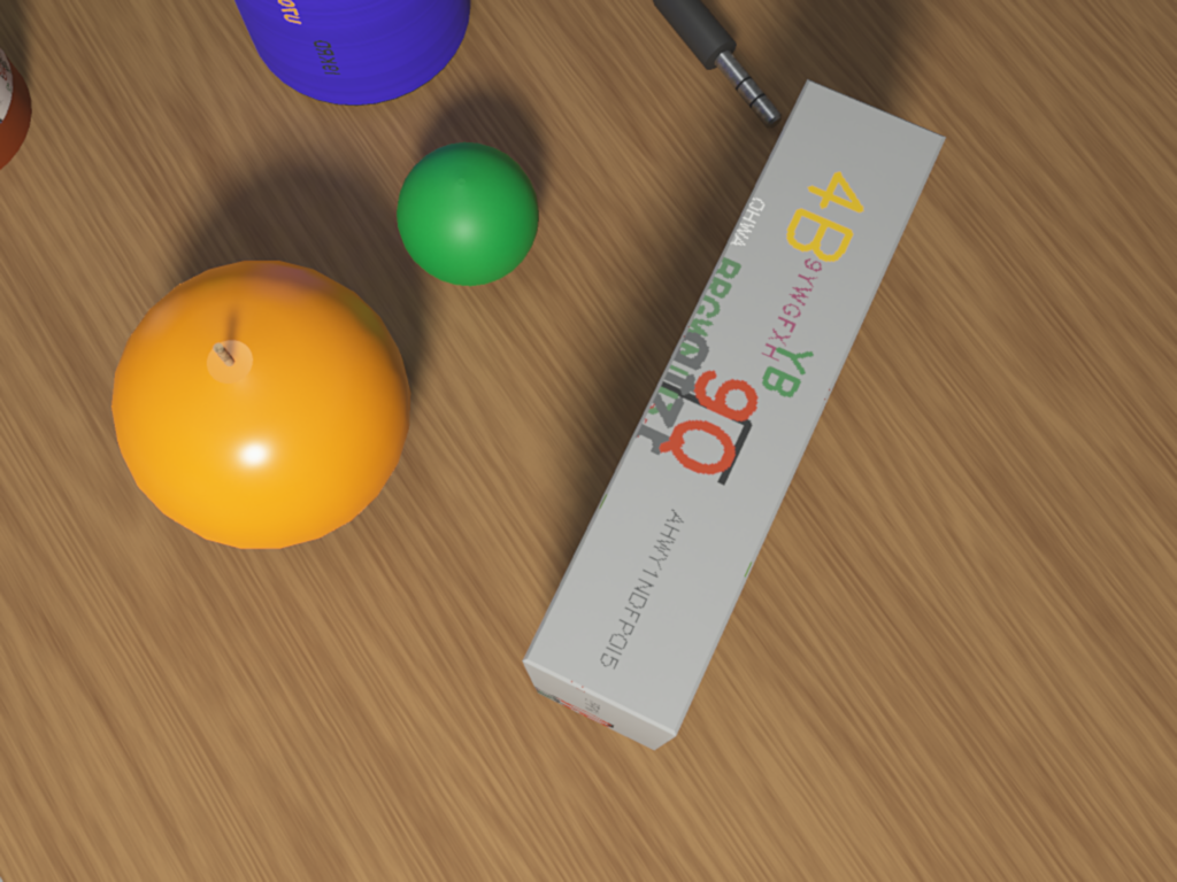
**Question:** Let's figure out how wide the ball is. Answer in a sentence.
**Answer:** The physical width of the ball comes out to 4.1 cm.

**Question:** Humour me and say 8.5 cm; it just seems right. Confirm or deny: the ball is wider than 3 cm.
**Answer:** Yes.

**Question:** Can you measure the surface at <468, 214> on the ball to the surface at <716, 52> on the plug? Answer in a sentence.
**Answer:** A string stretched from the surface at <468, 214> on the ball to the surface at <716, 52> on the plug would measure 10.9 cm.

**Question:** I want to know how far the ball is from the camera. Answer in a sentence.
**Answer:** Seen from the camera, the ball lies at a depth of 36.2 cm.

